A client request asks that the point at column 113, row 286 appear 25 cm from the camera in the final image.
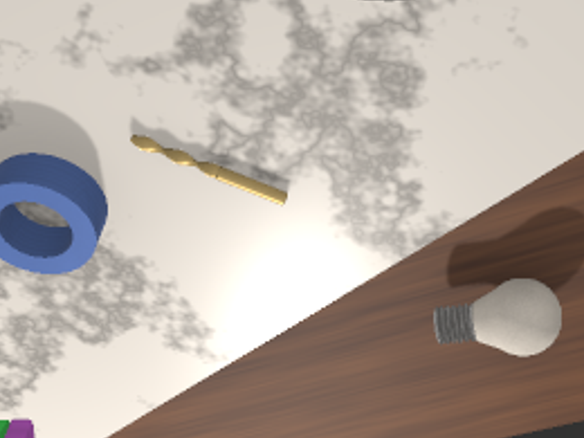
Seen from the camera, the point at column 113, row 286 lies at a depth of 55 cm.
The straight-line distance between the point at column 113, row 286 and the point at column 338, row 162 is 13 cm.
